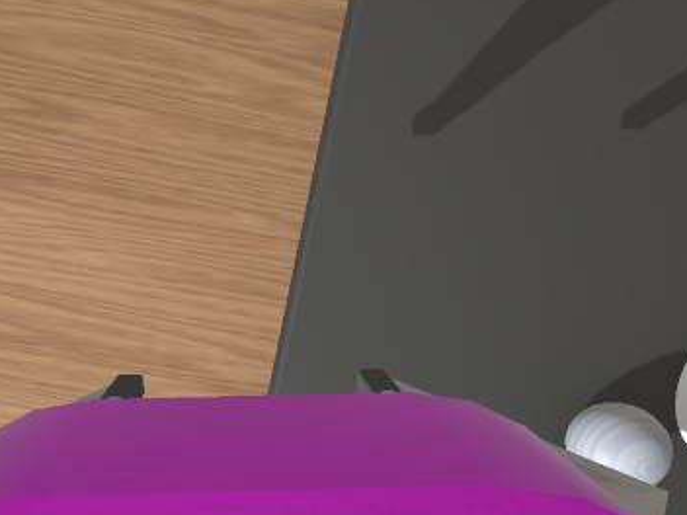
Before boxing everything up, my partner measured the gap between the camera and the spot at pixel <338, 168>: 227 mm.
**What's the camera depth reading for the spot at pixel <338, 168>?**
227 mm

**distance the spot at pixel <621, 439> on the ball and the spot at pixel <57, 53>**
1051 mm

